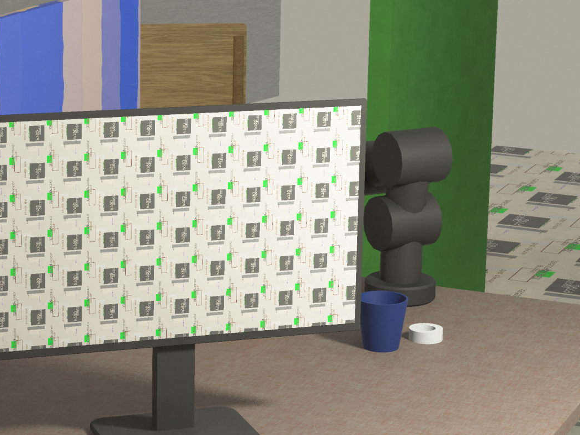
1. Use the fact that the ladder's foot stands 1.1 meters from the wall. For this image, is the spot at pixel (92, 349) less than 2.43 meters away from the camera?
No
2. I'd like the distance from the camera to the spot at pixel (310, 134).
About 2.99 meters.
